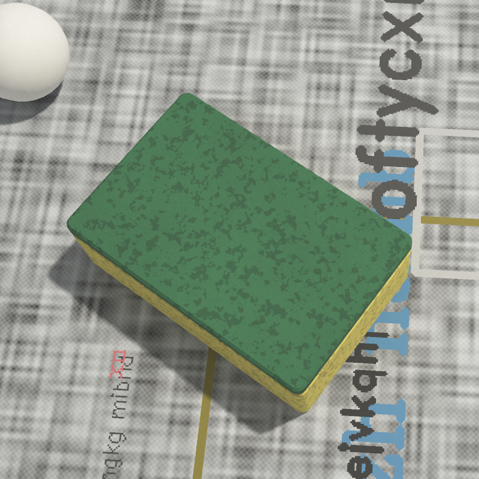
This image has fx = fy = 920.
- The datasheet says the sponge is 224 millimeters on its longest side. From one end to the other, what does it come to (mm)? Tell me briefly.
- Using the given value, 224 millimeters.
